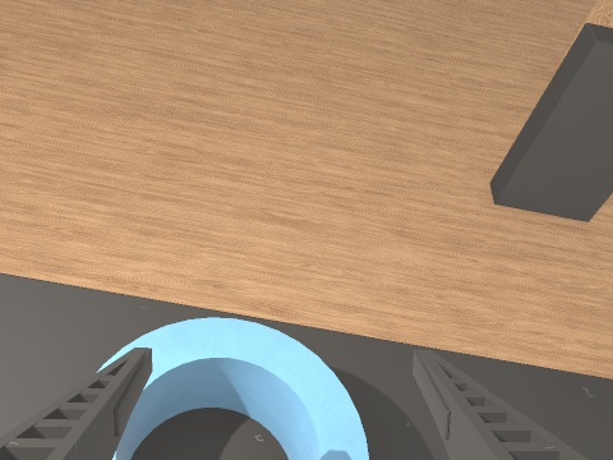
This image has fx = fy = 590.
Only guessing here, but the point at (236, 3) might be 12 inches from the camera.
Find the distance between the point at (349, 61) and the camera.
81.7 inches or so.

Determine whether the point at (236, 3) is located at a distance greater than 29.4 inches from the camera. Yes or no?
Yes.

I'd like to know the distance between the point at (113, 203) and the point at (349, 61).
Around 41.1 inches.

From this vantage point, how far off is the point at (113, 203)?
It's about 56.2 inches away.

